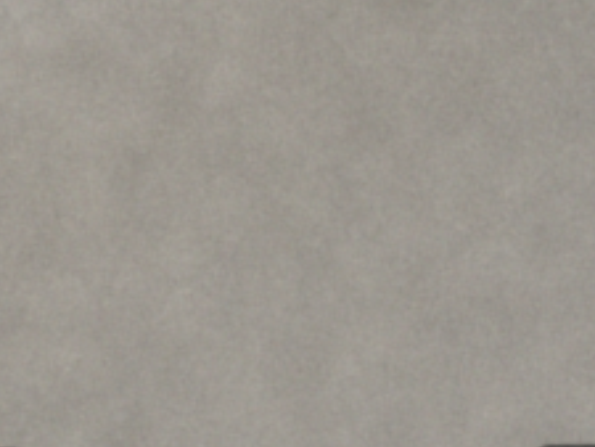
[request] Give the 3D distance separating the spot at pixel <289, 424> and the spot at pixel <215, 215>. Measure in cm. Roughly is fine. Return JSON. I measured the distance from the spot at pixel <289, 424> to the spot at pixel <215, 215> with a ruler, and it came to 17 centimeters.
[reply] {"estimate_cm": 17}
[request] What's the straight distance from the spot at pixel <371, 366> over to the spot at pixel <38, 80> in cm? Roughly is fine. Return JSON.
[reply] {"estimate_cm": 33}
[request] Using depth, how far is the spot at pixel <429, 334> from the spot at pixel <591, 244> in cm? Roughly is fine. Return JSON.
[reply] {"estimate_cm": 14}
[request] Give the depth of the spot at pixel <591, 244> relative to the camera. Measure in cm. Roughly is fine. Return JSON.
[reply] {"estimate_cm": 83}
